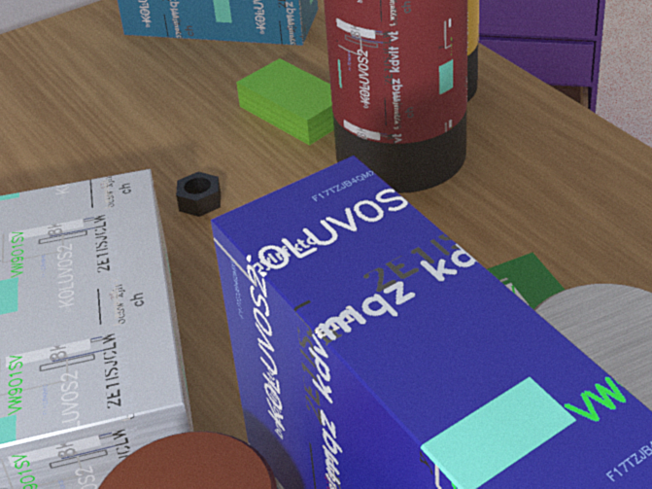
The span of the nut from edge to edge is 2.7 cm.
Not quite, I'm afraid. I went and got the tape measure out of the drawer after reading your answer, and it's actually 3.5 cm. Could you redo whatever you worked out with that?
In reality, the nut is 3.5 cm wide.
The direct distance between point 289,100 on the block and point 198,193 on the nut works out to 13.4 cm.
